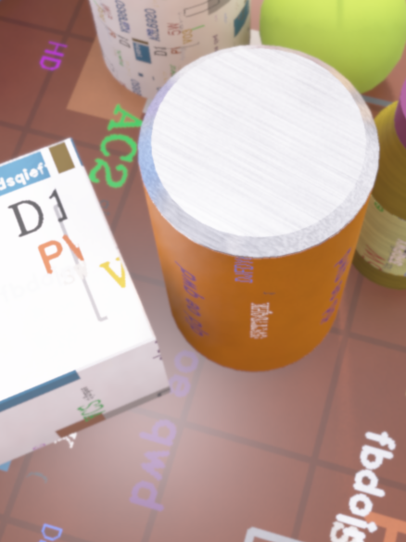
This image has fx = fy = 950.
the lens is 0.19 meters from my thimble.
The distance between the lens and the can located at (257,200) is 0.25 meters.
